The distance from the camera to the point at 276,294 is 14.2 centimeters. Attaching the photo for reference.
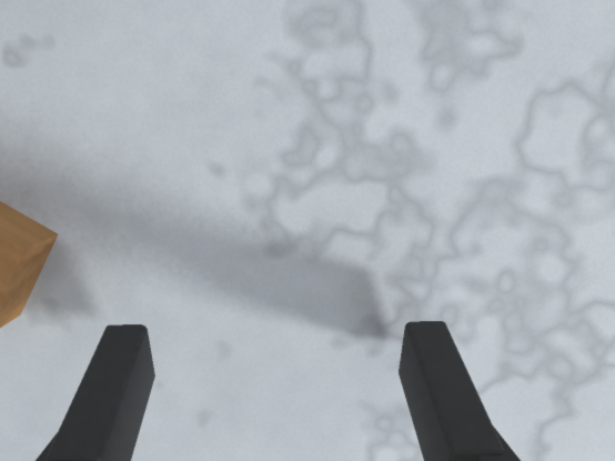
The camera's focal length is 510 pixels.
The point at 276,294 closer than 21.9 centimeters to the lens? Yep
